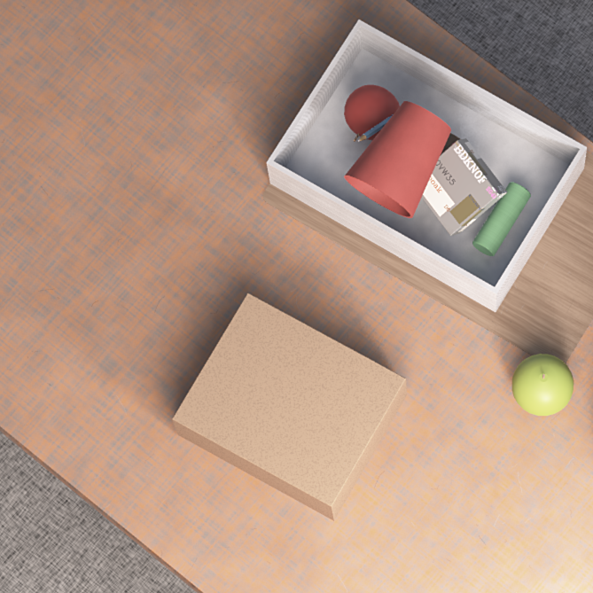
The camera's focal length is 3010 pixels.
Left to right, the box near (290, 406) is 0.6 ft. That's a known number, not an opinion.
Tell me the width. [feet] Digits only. 0.6
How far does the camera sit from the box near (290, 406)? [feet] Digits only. 9.5
